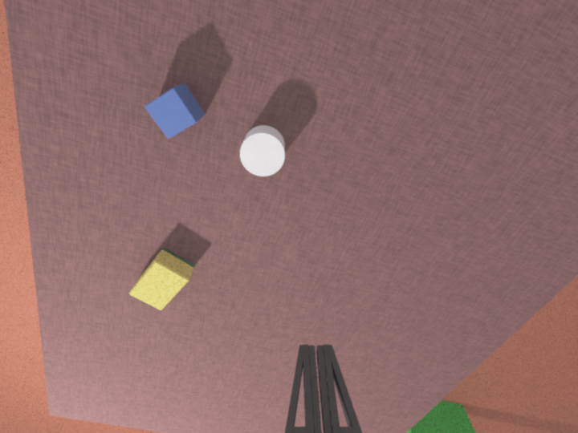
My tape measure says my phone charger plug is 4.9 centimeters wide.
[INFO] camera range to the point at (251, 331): 59.2 centimeters
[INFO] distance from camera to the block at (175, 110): 33.8 centimeters
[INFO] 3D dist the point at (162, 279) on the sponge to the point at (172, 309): 11.8 centimeters
